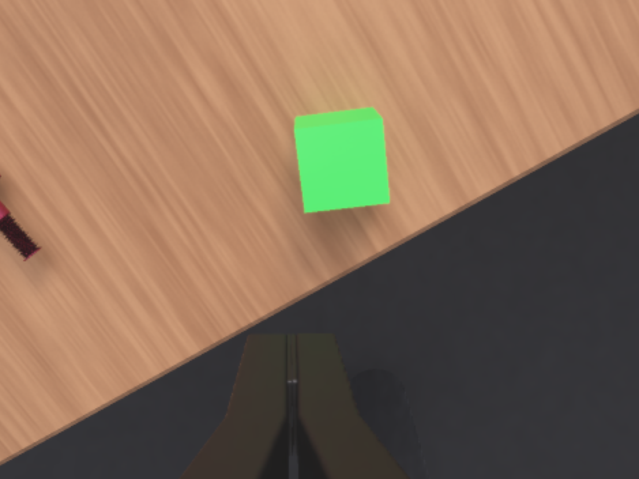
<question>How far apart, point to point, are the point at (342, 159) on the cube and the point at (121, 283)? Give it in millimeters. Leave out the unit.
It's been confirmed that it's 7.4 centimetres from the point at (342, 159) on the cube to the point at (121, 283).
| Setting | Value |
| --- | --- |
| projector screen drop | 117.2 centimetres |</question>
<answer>74</answer>
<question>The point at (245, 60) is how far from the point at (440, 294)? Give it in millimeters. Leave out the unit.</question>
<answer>746</answer>
